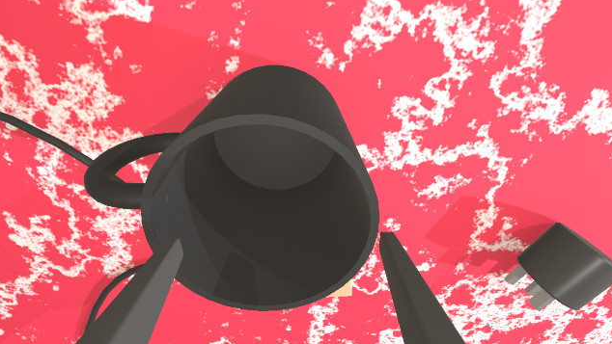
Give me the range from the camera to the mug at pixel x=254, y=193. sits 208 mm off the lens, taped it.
Depth: 208 mm.
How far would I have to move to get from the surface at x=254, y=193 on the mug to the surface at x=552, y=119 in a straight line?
It comes to 196 mm.
